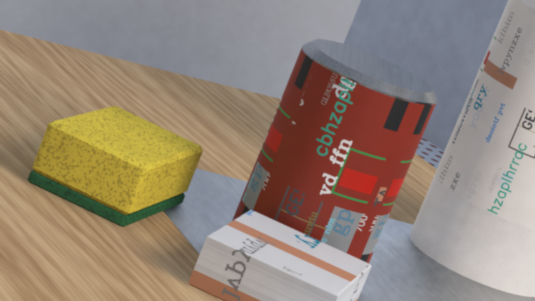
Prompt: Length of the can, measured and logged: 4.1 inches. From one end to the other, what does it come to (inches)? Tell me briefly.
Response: You said it's 4.1 inches.

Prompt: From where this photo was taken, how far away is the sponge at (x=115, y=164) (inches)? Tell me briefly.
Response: 39.8 inches from the camera.

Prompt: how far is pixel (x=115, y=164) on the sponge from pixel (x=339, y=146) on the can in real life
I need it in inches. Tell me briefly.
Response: It comes to 4.4 inches.

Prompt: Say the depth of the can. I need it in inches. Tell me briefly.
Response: The camera is 40.6 inches from the can.

